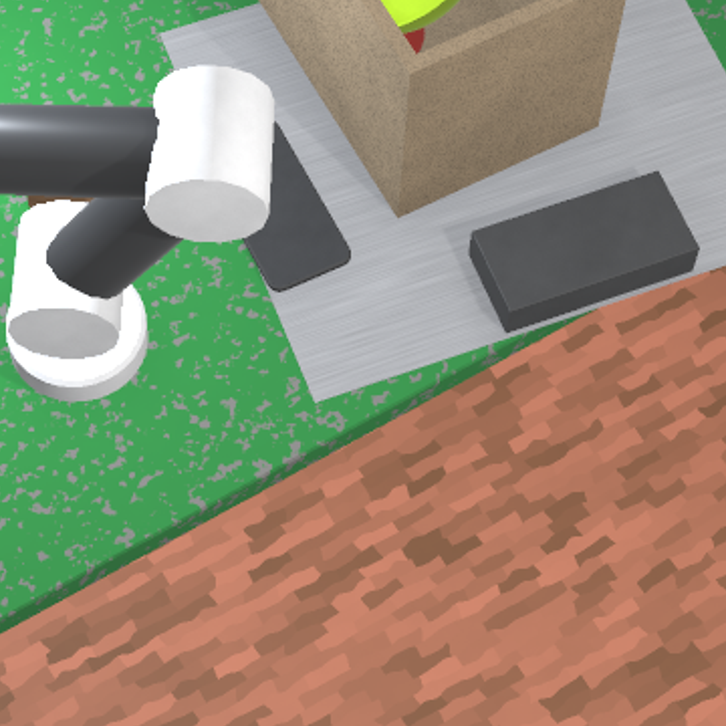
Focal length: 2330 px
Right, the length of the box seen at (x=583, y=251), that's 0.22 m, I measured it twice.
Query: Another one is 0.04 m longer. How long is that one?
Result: That would be 0.26 m.
